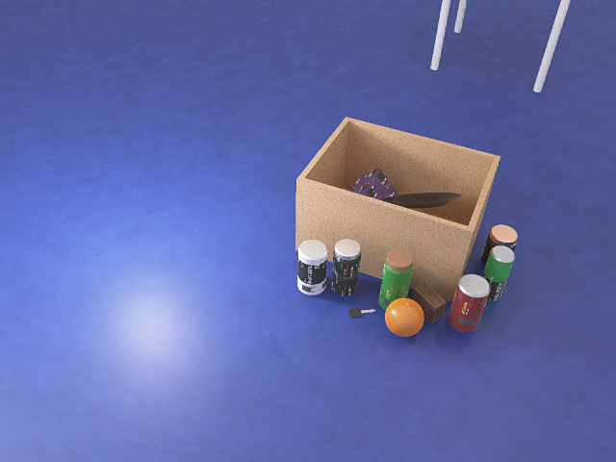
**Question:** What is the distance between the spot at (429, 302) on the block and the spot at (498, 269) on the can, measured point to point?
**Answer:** 0.17 m

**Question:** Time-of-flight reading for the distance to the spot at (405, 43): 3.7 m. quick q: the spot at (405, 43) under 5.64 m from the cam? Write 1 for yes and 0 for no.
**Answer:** 1

